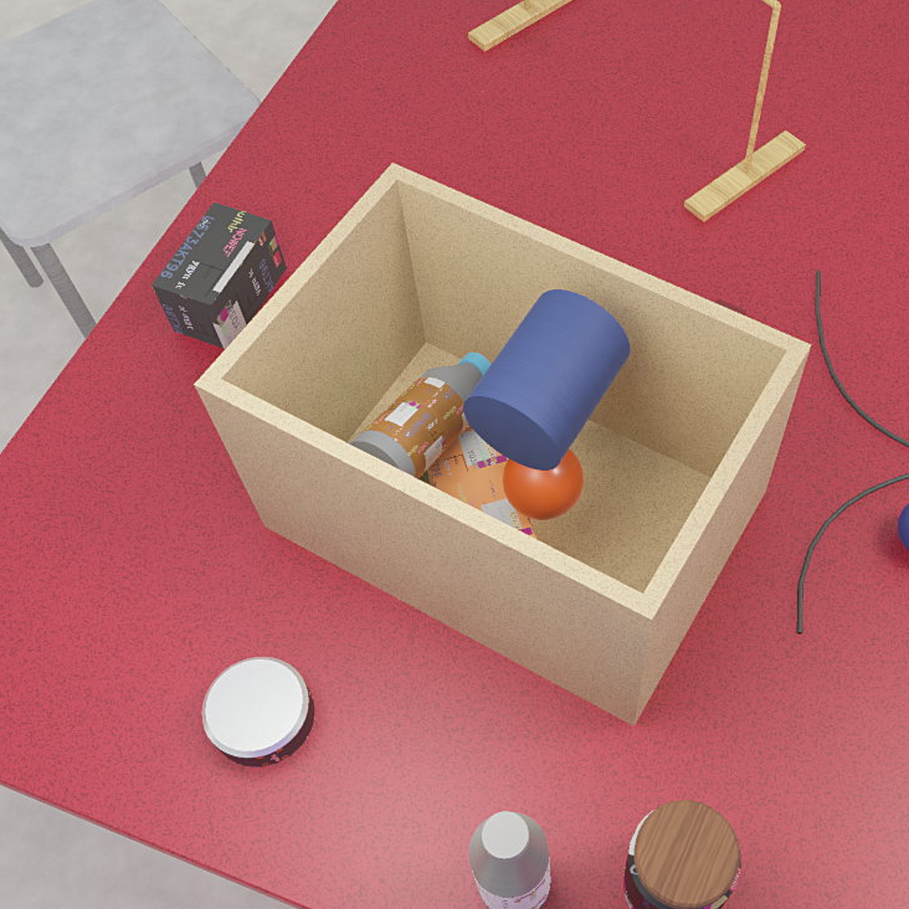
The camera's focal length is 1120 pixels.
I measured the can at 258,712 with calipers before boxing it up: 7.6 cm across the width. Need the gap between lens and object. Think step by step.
Real size = 7.6 cm (given)
Opposite edges: (220, 750), (297, 673)
Size in the image = sqrt((297 - 220)^2 + (750 - 673)^2) = 109 px
Distance from the camera = focal length * real size / size in the image = 1120 * 7.6 / 109 = 78.1 cm
